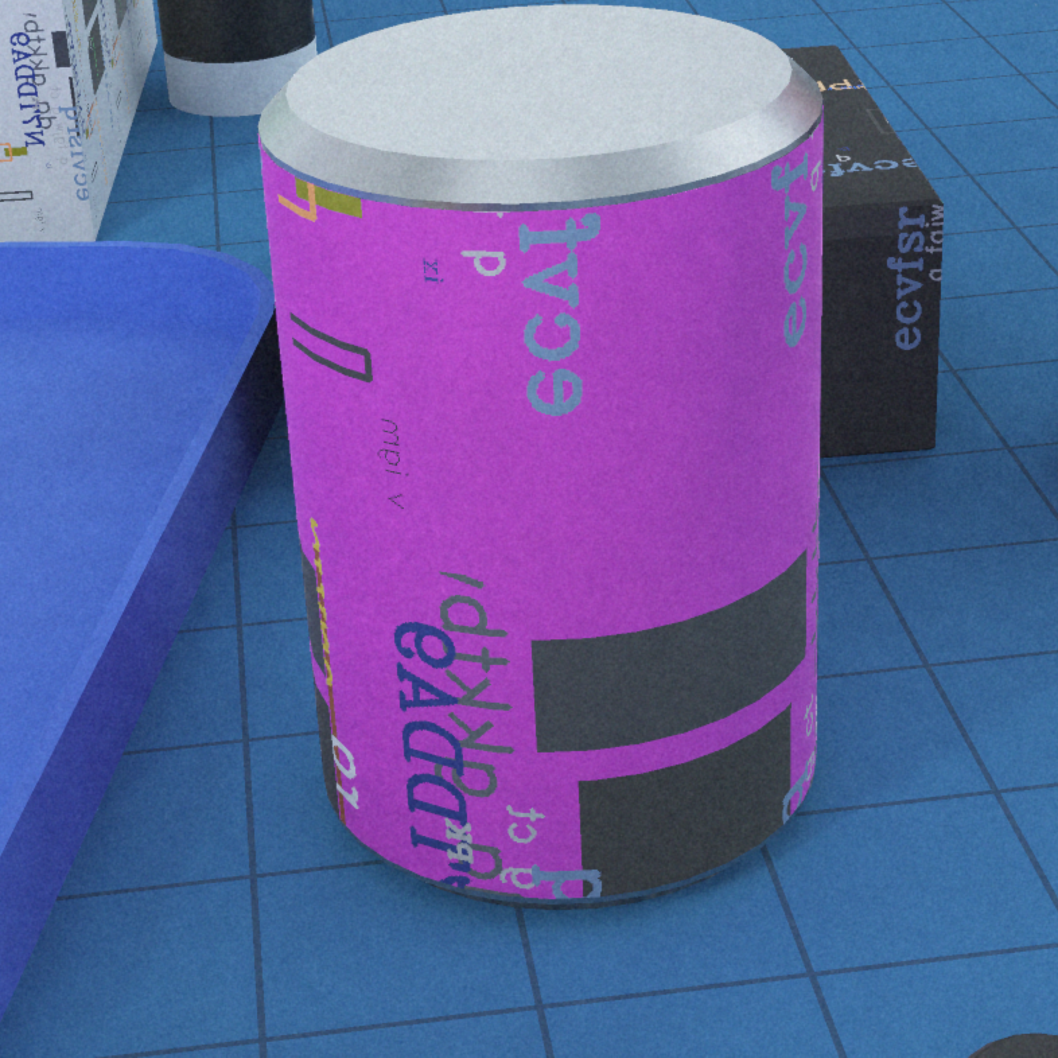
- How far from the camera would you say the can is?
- ~30cm
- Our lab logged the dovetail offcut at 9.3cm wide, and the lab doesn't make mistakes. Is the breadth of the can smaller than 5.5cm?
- no
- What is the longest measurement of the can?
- ~12.6cm
